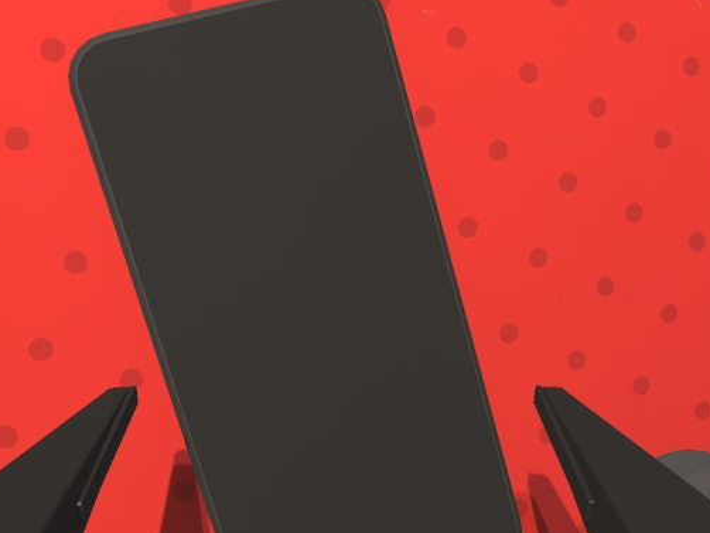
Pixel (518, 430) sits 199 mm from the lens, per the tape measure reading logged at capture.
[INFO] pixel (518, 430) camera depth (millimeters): 199
